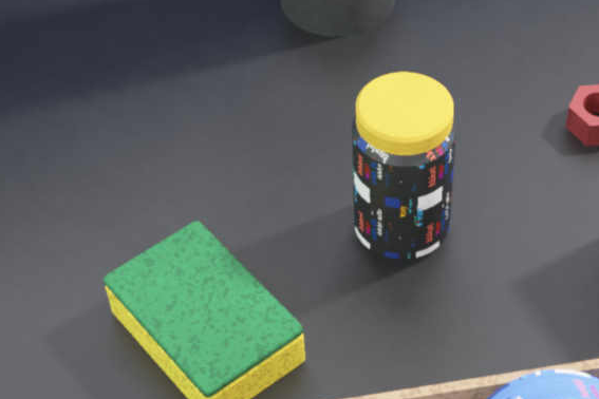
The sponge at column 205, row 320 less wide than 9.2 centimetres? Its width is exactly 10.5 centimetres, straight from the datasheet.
no
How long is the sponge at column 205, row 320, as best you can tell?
15.6 centimetres
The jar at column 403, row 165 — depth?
103 centimetres
